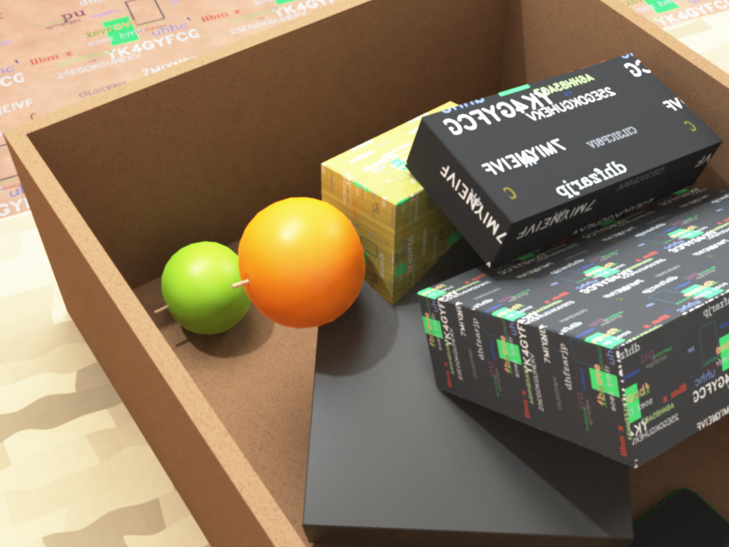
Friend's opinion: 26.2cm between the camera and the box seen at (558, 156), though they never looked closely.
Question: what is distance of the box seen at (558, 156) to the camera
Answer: 57.5cm

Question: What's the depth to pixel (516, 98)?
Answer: 60cm

